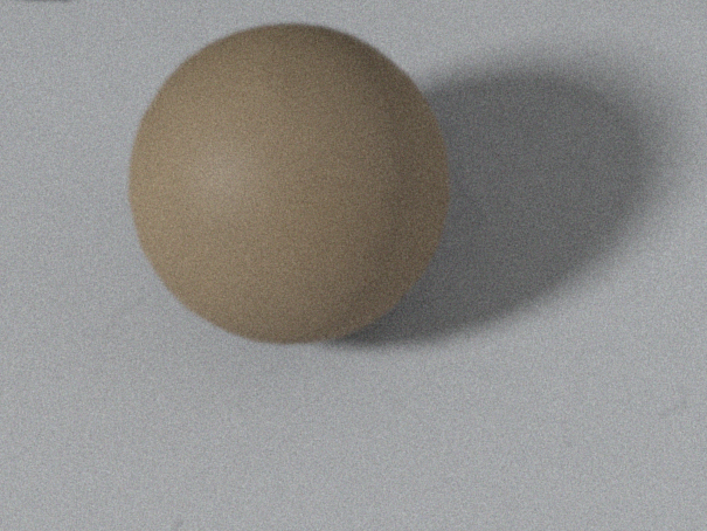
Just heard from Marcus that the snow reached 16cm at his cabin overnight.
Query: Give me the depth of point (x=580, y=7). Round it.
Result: Approximately 49cm
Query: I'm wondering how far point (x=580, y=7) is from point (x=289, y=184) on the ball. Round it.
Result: Approximately 8cm
